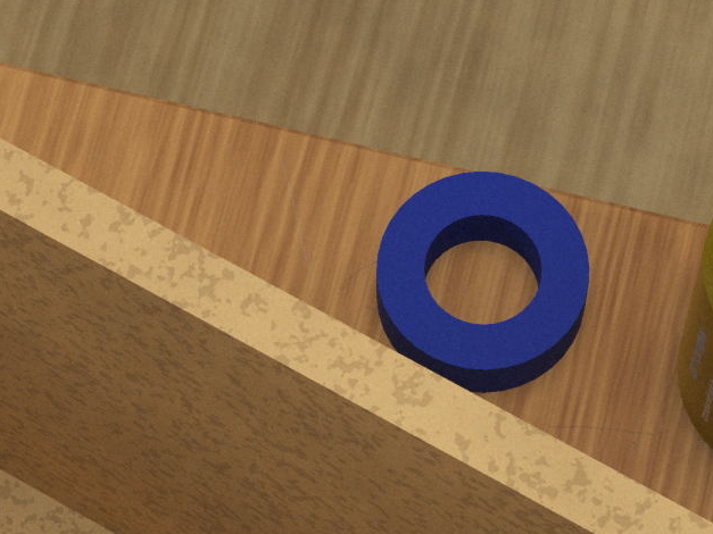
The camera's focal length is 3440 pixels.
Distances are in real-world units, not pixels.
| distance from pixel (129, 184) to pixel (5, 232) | 9 in |
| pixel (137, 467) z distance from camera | 33.5 in |
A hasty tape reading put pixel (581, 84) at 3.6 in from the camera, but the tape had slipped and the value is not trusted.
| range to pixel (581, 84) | 69.1 in |
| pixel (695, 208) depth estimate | 68.1 in |
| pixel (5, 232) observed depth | 29 in |
